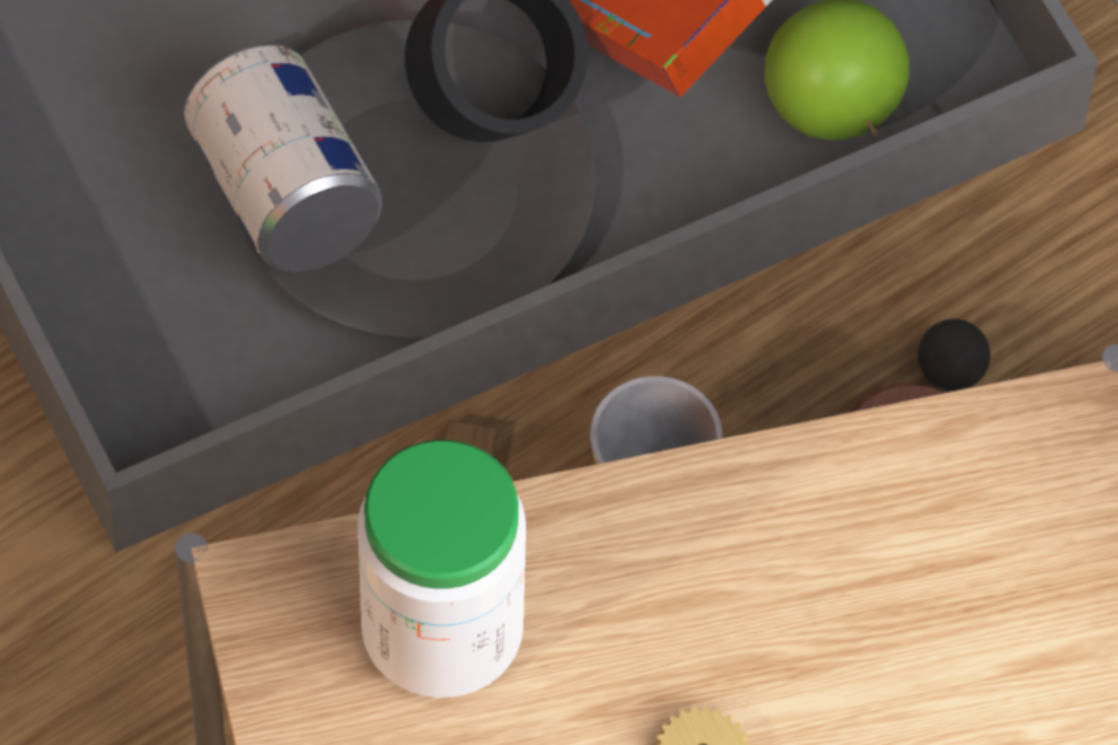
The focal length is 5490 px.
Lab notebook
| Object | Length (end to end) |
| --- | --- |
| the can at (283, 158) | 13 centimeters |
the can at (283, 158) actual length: 13 centimeters.
